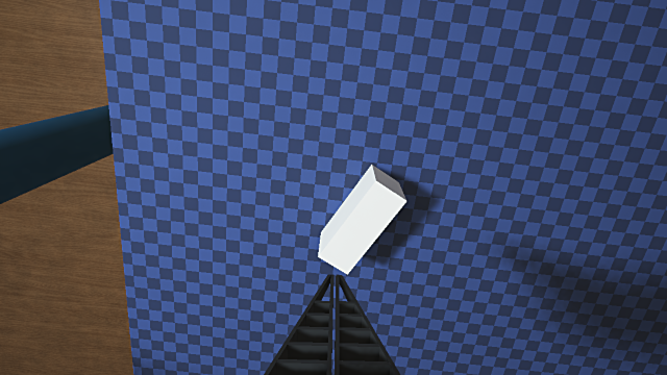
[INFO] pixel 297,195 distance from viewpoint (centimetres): 32.6
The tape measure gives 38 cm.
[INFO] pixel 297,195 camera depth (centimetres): 38
